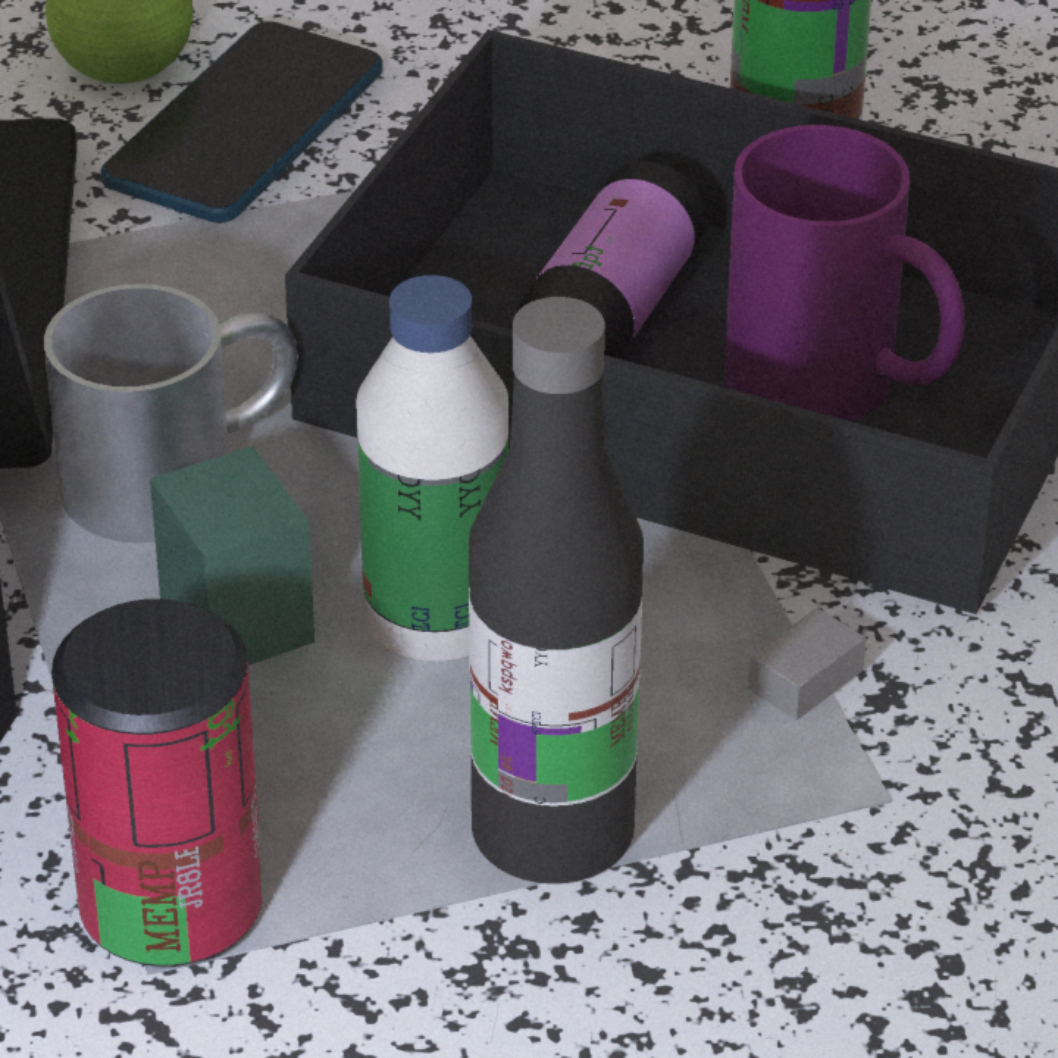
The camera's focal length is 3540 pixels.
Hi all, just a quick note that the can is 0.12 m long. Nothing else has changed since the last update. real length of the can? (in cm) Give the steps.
True span = 12.0 cm, as given
Answer: 12.0 cm
